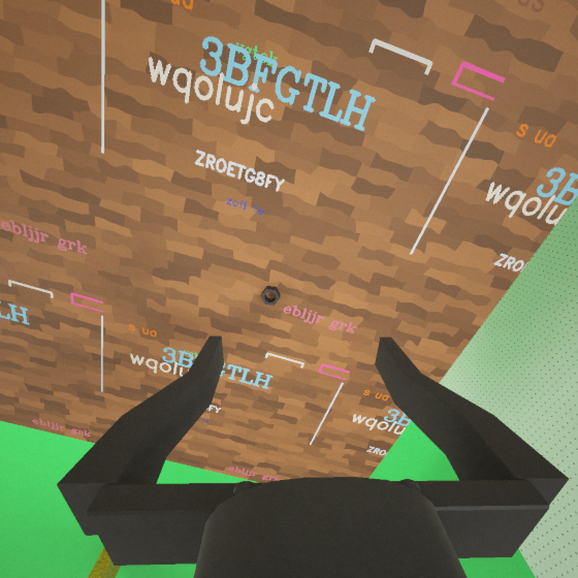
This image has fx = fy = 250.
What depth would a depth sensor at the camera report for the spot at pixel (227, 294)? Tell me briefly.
The spot at pixel (227, 294) has a depth from the camera of 24.7 cm.
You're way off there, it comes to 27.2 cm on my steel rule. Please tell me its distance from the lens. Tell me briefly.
The spot at pixel (227, 294) is at a depth of 27.2 cm.
